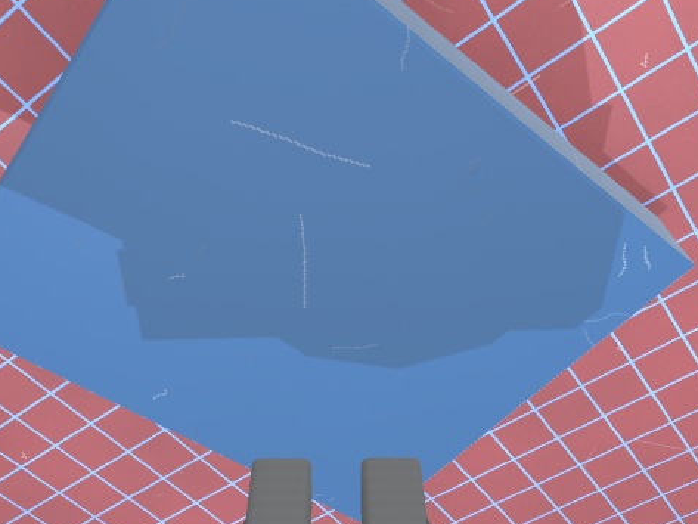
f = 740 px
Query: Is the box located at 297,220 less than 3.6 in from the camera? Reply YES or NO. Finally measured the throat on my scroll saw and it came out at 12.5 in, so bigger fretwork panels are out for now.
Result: NO
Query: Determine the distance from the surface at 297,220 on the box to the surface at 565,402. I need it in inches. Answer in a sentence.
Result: The vector from the surface at 297,220 on the box to the surface at 565,402 has a length of 4 in.
